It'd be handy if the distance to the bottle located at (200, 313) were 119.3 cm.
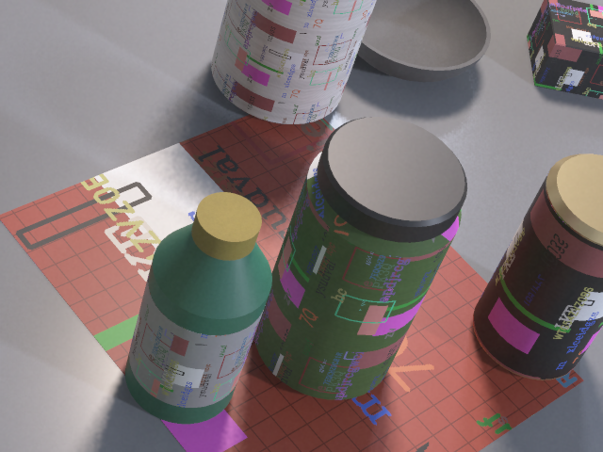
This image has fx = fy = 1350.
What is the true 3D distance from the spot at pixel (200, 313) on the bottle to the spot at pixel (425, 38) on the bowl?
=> A straight line from the spot at pixel (200, 313) on the bottle to the spot at pixel (425, 38) on the bowl would be 38.4 cm long.
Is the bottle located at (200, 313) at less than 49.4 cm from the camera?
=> no
